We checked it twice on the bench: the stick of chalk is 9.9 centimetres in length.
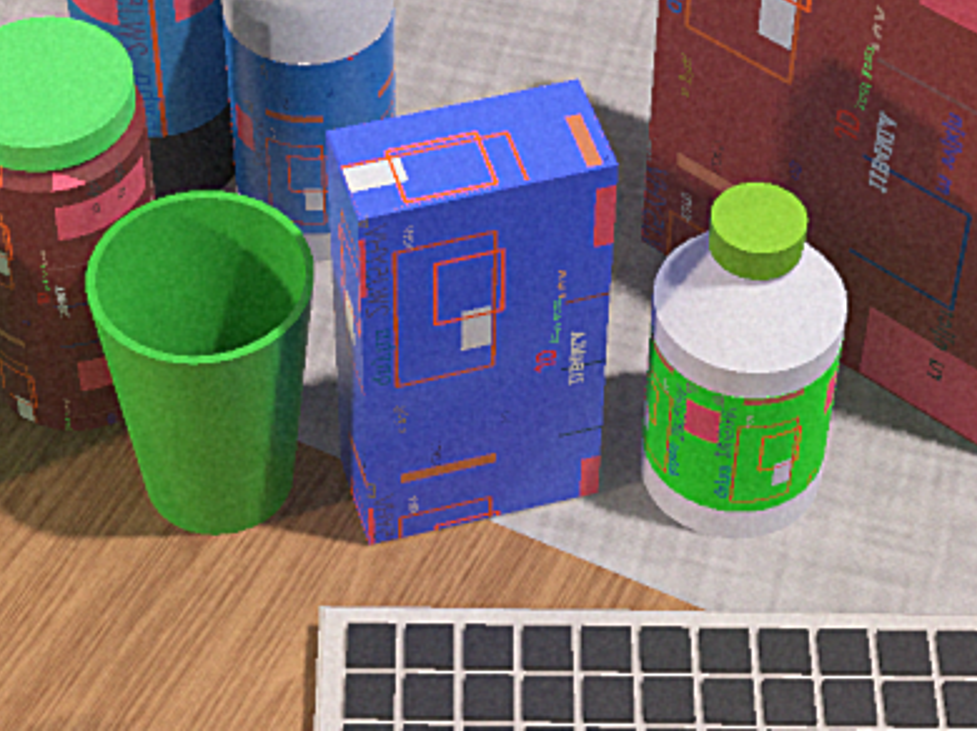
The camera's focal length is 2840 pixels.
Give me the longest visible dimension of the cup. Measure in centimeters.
About 11.7 centimetres.
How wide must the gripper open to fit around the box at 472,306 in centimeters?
About 8.8 centimetres.
